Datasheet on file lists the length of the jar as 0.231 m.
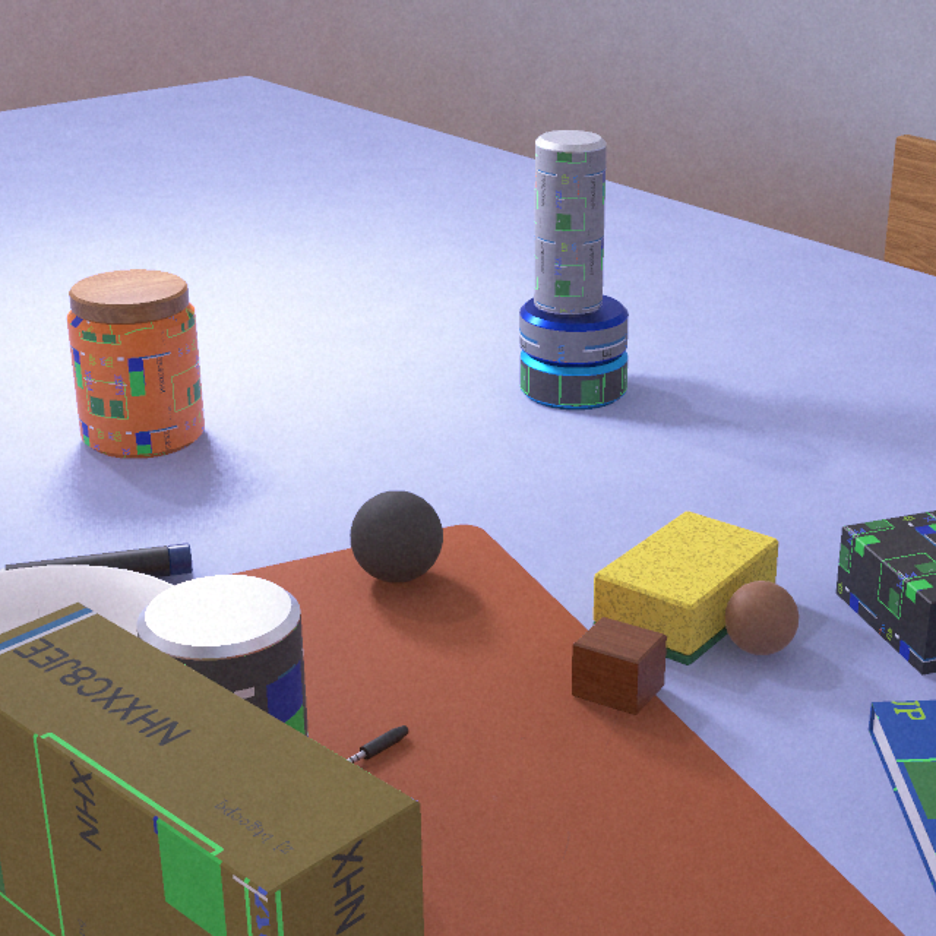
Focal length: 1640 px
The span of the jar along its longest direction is 0.231 m.
